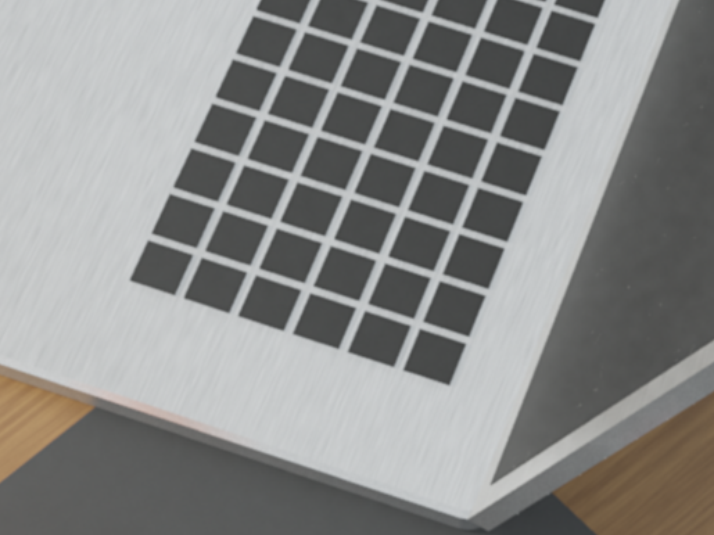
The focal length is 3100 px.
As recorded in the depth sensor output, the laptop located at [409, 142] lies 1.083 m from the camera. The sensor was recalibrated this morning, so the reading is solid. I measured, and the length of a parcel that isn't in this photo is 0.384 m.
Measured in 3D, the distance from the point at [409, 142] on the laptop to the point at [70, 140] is 0.119 m.
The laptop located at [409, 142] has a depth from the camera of 1.083 m.
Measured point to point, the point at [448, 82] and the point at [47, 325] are 0.168 m apart.
